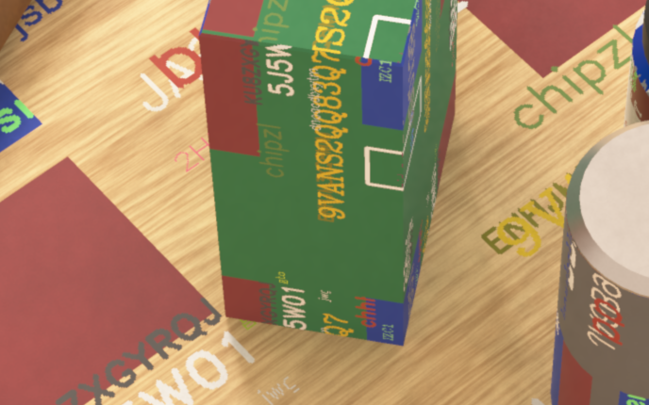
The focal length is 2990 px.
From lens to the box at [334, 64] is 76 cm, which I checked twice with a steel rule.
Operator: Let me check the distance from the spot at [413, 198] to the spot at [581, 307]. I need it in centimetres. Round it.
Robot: 7 cm
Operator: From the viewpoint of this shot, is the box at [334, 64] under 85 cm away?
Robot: yes
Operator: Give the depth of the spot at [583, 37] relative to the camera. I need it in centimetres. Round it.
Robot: 93 cm
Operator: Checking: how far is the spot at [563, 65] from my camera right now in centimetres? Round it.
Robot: 92 cm
